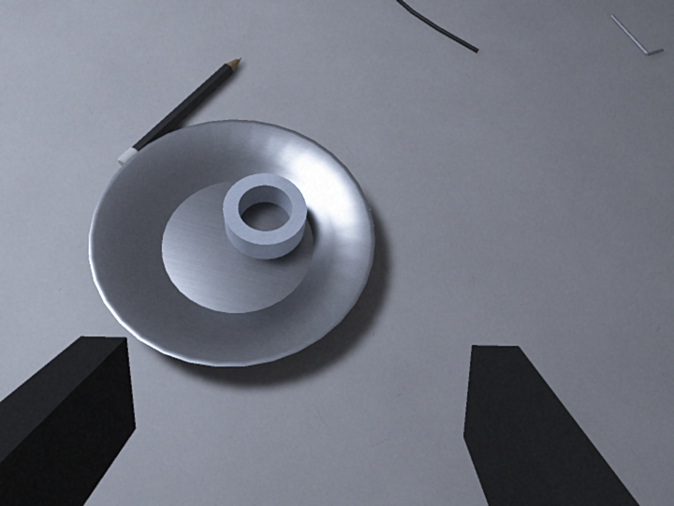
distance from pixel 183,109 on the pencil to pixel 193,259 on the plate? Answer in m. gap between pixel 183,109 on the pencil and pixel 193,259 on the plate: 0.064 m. 0.064
